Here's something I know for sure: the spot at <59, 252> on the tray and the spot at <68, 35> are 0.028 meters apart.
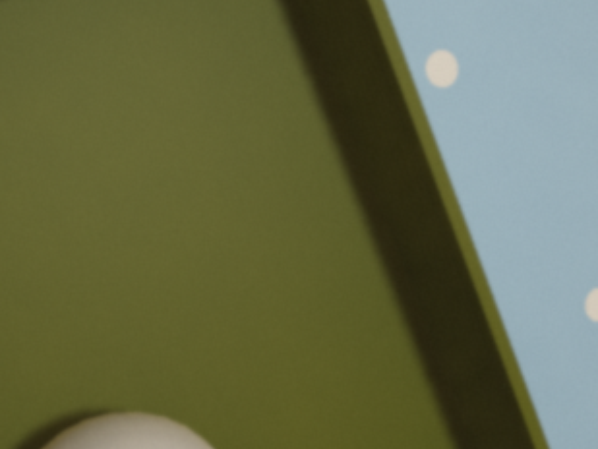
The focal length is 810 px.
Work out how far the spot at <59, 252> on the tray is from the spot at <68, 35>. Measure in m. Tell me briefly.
0.028 meters
